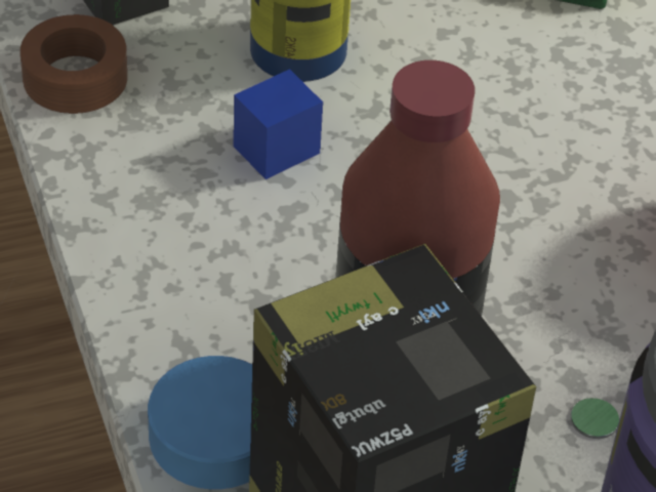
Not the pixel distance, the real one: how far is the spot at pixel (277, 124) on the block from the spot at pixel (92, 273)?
approx 110 mm
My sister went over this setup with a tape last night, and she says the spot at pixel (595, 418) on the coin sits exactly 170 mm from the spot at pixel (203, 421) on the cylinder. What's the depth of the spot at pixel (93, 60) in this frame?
955 mm.
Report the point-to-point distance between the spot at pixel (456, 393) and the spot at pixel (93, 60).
Straight line: 373 mm.
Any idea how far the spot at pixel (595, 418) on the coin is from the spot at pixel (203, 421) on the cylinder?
That's given as 170 mm.
